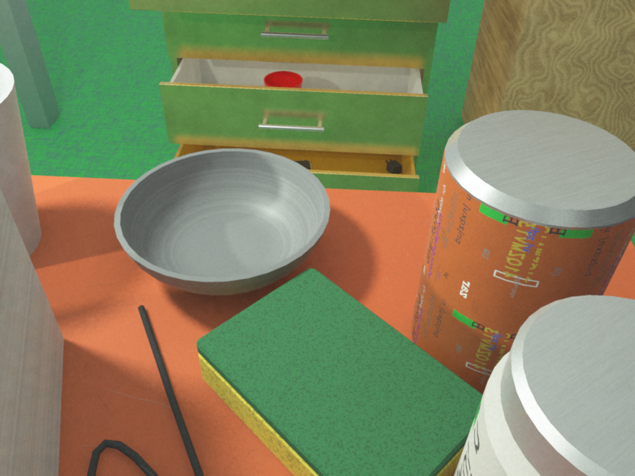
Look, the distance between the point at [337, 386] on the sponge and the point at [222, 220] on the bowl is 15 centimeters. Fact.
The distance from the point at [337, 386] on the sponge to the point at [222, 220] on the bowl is 15 centimeters.
